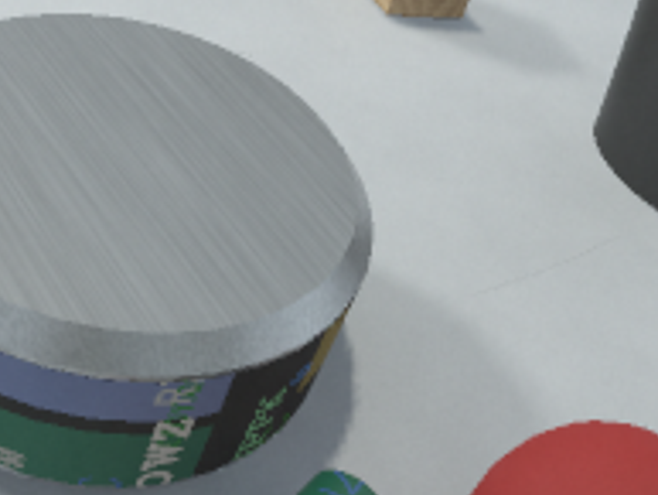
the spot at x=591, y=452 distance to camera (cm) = 12.8
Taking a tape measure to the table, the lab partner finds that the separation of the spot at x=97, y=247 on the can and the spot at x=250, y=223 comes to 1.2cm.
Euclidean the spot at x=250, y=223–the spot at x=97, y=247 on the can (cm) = 1.2
